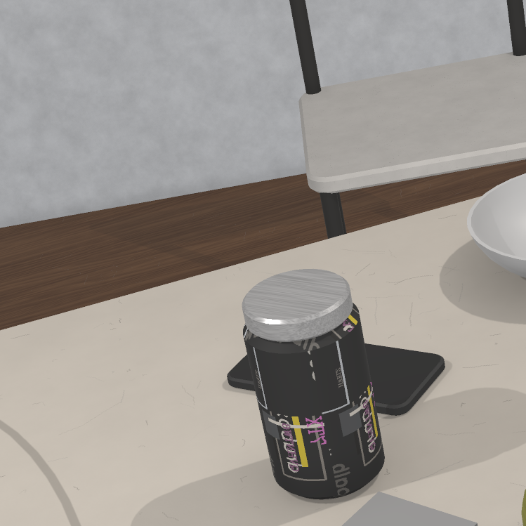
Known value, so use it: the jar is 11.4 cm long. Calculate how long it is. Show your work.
True size = 11.4 cm (as stated)
There's nothing to calculate: the length is 11.4 cm.
